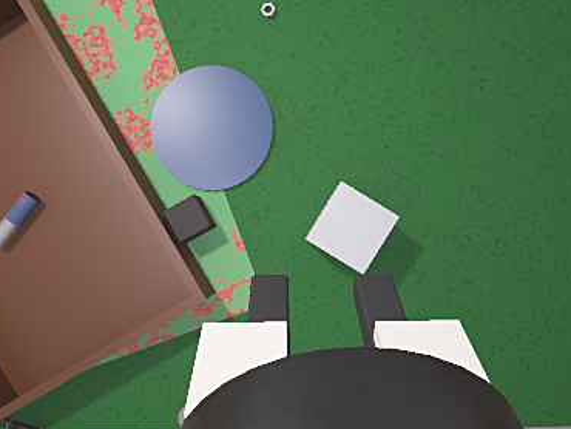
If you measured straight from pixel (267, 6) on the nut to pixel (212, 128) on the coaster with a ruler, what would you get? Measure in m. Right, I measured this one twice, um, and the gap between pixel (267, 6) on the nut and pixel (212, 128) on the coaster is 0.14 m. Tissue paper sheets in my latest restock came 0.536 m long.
0.14 m
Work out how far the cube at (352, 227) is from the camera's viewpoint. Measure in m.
0.432 m
